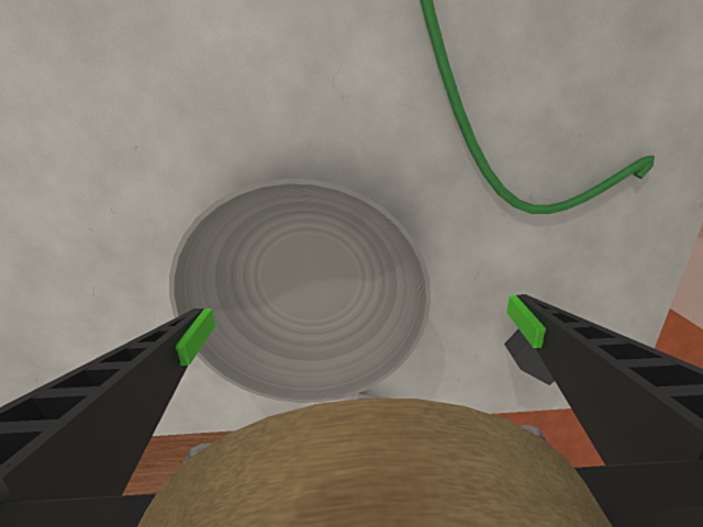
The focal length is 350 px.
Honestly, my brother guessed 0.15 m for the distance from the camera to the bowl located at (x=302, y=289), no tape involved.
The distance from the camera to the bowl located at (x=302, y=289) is 0.275 m.
